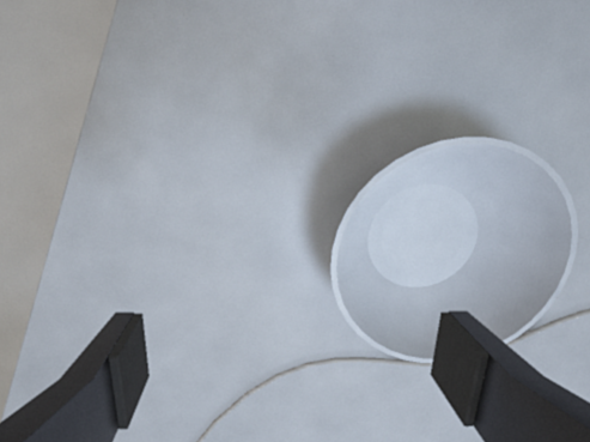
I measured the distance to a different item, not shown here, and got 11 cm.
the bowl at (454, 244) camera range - 23.2 cm.
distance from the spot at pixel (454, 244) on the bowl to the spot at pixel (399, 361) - 9.1 cm.
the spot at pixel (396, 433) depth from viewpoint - 28.1 cm.
